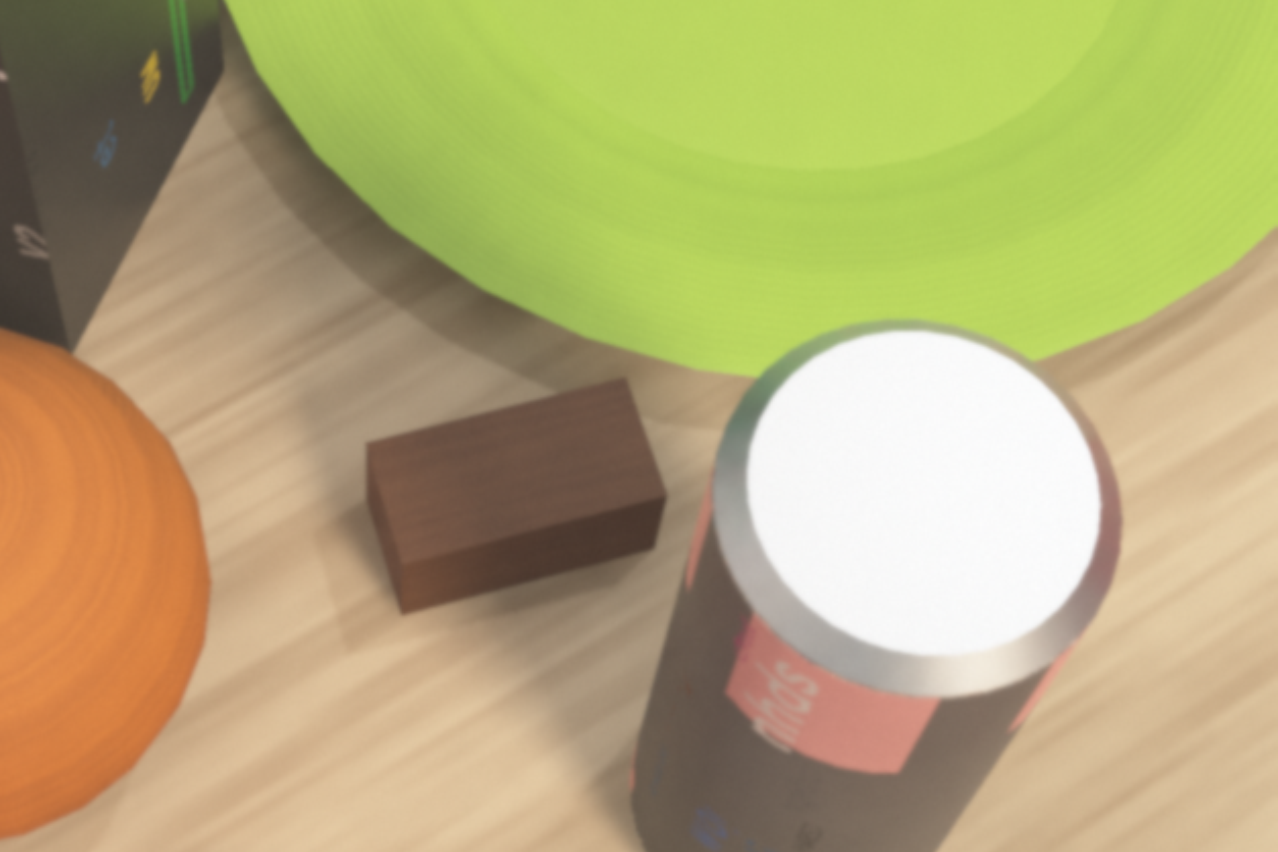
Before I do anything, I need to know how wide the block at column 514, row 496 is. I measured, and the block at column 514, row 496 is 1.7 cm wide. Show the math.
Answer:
True size ≈ 1.7 cm, as given
There's nothing to calculate: the width is 1.7 cm.
